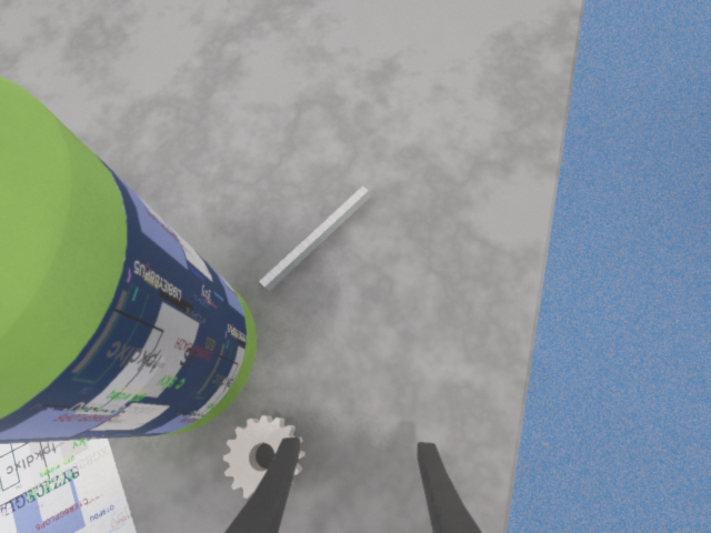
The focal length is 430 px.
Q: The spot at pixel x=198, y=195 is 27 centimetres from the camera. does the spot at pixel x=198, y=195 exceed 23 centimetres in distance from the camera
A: Yes.
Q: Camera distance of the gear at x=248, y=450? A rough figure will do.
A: Roughly 21 centimetres.
